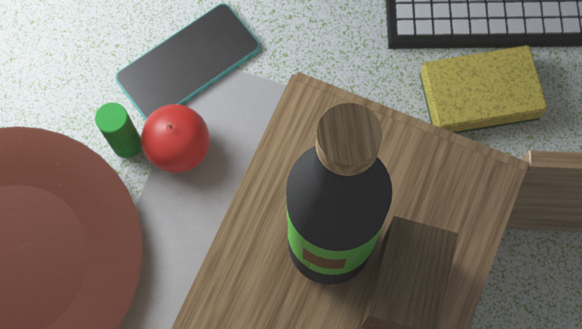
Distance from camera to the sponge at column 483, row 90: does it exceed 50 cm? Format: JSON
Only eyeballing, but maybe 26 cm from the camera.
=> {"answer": true}
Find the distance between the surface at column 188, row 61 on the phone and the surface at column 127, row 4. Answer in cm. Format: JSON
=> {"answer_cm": 10}
